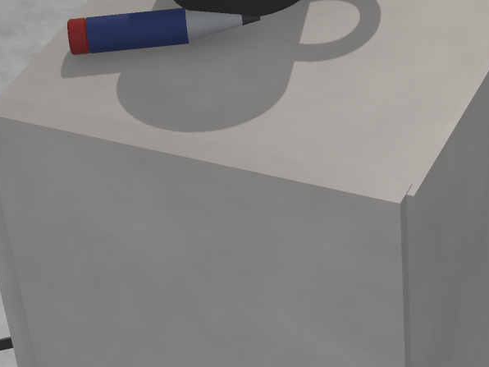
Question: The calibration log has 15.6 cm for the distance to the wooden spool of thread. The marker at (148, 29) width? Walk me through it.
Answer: Depth ~ 84.1 cm
Edges: (162, 10), (166, 45)
Apparent size = sqrt((166 - 162)**2 + (45 - 10)**2) = 35 px
Focal length ~ 1780 px
Actual size = depth * apparent size / focal length = 84.1 * 35 / 1780 = 1.7 cm
